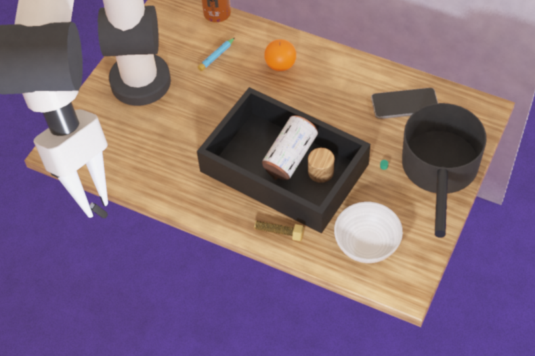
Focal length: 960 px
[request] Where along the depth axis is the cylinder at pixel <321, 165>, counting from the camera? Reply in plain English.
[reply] Its depth is about 1.98m.
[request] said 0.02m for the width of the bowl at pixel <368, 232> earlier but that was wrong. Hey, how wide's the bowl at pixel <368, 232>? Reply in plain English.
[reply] 0.13m
